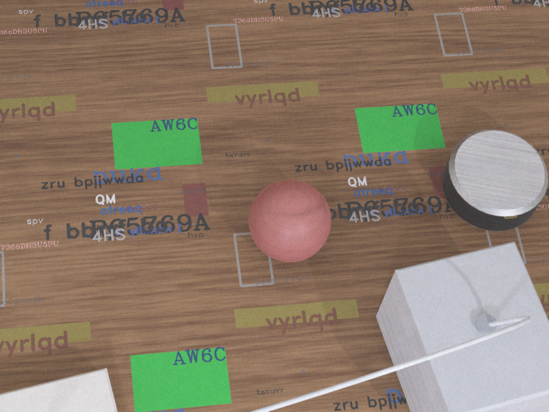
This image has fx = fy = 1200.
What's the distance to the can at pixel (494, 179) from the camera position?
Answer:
Approximately 39 inches.
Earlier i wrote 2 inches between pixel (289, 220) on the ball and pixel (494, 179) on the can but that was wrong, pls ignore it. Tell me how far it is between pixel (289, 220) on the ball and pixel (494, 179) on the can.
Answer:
Just about 7 inches.
